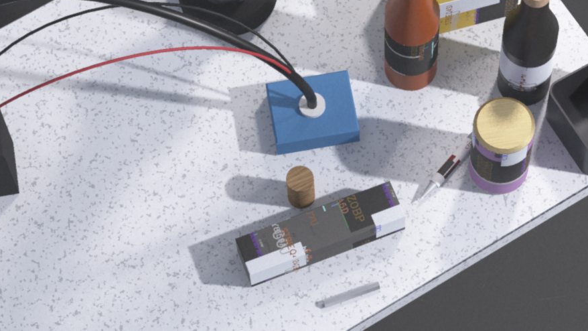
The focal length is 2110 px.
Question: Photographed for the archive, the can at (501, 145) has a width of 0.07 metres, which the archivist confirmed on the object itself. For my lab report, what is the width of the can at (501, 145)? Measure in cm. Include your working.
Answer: Actual size ~ 7.0 cm (given)
Answer: 7.0 cm
